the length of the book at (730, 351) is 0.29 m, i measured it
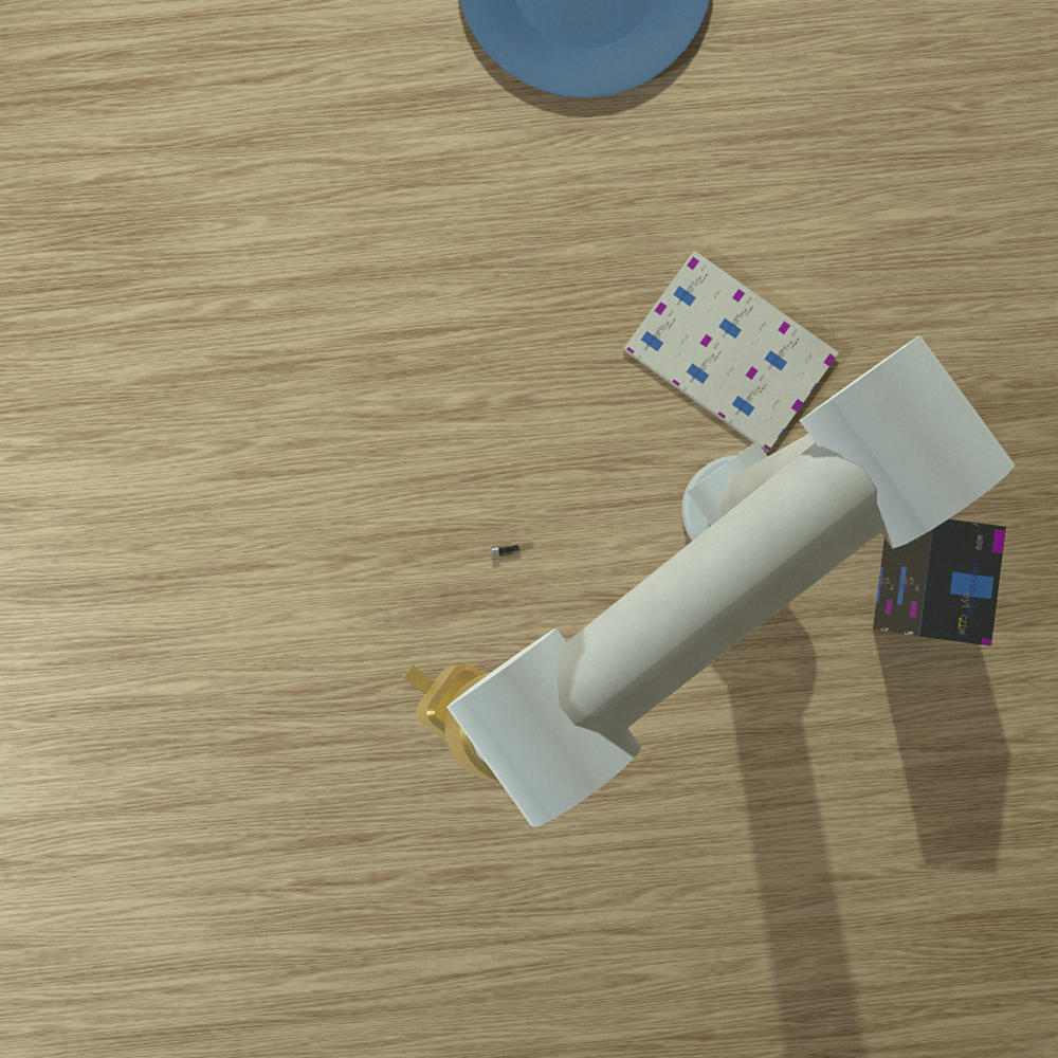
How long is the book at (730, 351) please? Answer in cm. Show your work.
Real size = 29.0 cm, as given
Answer: 29.0 cm
